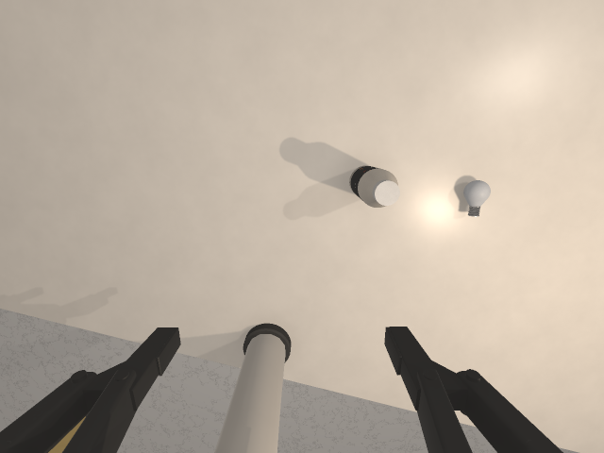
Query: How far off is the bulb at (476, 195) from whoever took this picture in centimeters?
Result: 44.7 centimetres
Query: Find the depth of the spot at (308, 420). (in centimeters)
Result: 179.6 centimetres
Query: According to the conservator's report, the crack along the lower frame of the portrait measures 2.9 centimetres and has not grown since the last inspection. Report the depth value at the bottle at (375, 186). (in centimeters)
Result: 35.1 centimetres
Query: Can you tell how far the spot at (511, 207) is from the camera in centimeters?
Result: 48.4 centimetres
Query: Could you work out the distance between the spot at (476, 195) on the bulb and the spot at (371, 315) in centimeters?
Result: 27.3 centimetres
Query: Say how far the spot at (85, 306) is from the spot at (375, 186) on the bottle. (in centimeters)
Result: 57.3 centimetres
